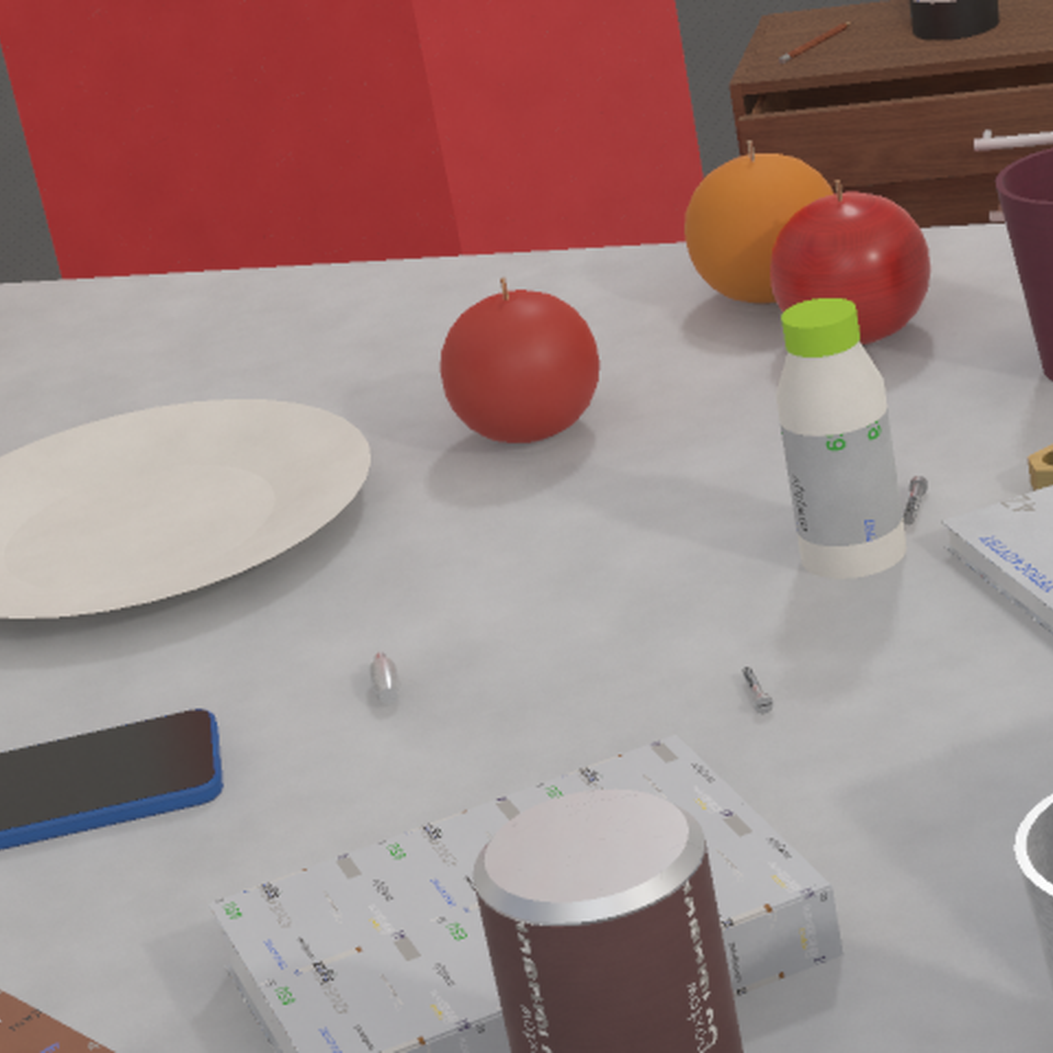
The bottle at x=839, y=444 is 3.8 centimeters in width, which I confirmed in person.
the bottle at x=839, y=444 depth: 103.9 centimeters
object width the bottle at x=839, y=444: 3.8 centimeters
